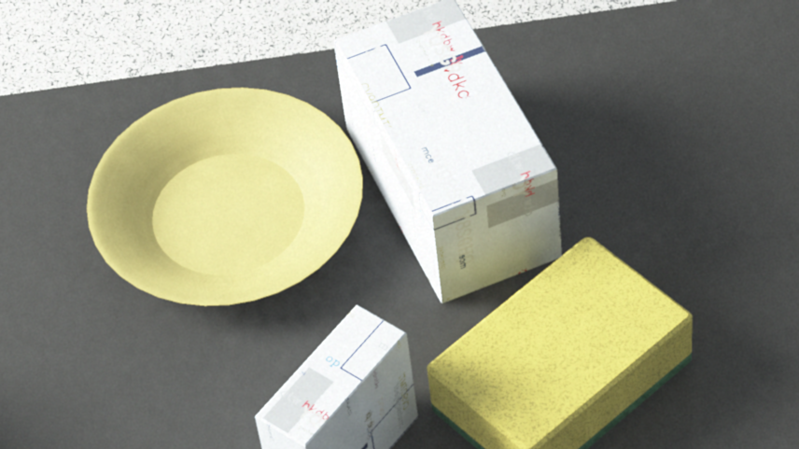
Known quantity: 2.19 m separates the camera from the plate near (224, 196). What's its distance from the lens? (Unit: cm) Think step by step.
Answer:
Distance = 219.0 cm (from the question)
There's nothing to calculate: the depth is 219.0 cm.
